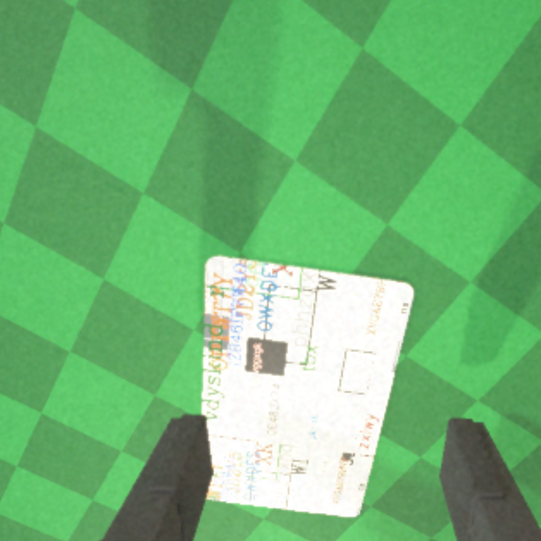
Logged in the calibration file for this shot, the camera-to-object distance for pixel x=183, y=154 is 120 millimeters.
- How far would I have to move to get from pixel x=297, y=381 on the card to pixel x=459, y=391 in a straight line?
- 47 millimeters
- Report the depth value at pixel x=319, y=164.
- 116 millimeters
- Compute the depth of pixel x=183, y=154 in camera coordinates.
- 120 millimeters
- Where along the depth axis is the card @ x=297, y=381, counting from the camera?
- 136 millimeters
